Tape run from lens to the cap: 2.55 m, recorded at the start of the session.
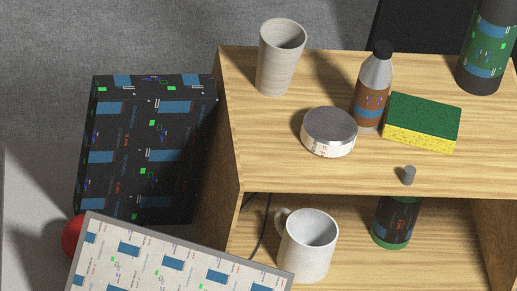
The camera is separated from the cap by 2.55 m.
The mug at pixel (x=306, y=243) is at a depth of 2.78 m.
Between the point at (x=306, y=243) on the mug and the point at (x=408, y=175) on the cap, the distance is 0.28 m.
